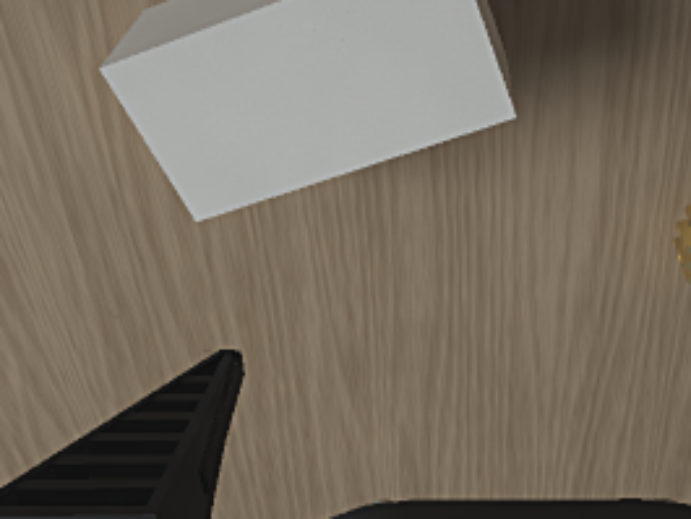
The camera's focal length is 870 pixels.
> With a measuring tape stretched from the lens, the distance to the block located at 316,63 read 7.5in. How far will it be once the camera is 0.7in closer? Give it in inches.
6.8
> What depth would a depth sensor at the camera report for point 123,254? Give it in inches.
10.7
